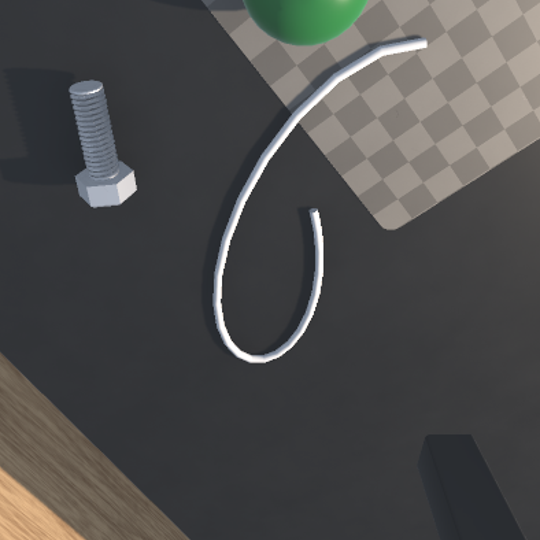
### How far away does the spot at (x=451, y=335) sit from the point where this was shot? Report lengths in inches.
around 21 inches

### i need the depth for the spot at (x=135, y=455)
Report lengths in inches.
around 23 inches

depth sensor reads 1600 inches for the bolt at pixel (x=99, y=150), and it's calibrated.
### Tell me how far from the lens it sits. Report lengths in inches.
1600 inches can't be right. It looks like about 15 inches.

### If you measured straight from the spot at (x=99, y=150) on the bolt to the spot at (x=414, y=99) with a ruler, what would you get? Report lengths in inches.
around 8 inches

